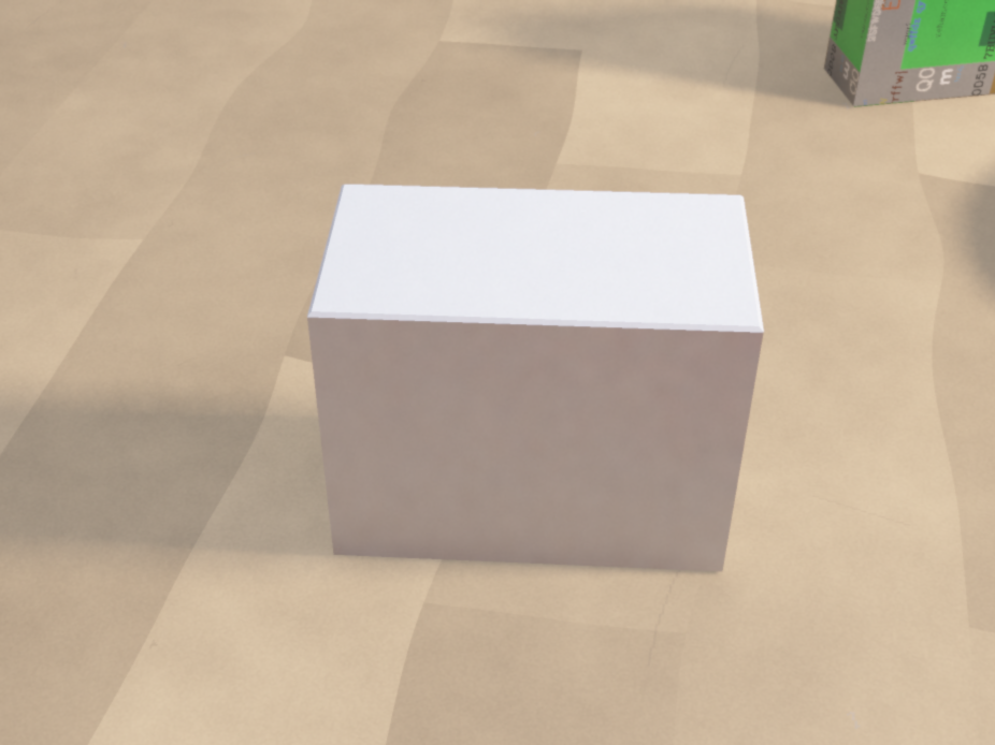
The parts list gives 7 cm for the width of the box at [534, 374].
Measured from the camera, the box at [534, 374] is 22 cm away.
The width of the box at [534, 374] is 7 cm.
